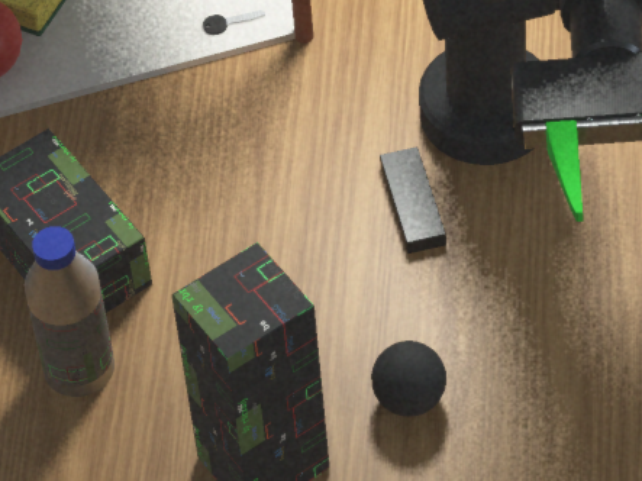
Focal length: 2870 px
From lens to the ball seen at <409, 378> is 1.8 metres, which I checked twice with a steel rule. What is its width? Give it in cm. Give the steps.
Distance from the camera ≈ 180.0 cm (from the question)
Opposite edges: (371, 378), (445, 378)
Span in pixels = 445 - 371 = 74 px
True span = distance from the camera * span in pixels / focal length = 180.0 * 74 / 2870 = 4.6 cm
